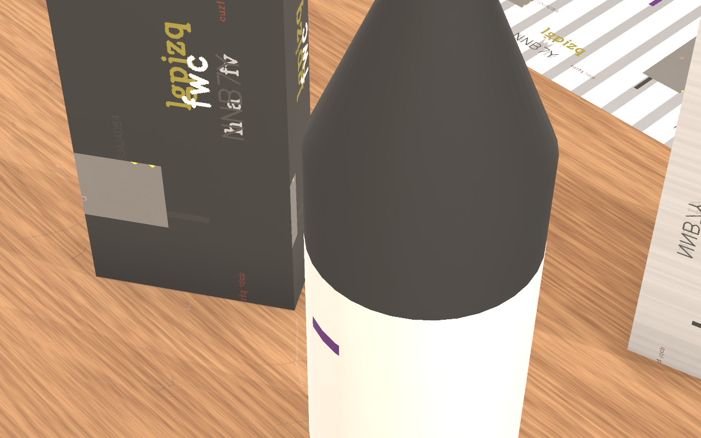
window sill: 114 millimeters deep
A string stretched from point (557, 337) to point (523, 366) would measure 156 millimeters.
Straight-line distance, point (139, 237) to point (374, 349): 211 millimeters.
